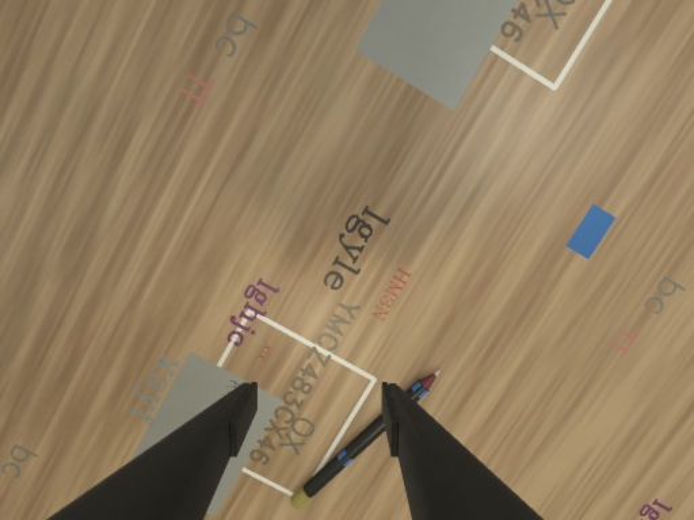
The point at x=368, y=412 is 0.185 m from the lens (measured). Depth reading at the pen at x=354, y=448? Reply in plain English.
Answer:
The pen at x=354, y=448 has a depth from the camera of 0.18 m.
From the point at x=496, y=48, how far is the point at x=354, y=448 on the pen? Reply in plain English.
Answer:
In the real scene, the point at x=354, y=448 on the pen and the point at x=496, y=48 are separated by 0.205 m, point to point.
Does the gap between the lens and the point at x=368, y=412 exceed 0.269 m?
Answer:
no
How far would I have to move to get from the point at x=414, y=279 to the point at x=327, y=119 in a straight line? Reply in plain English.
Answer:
A straight line from the point at x=414, y=279 to the point at x=327, y=119 would be 0.087 m long.
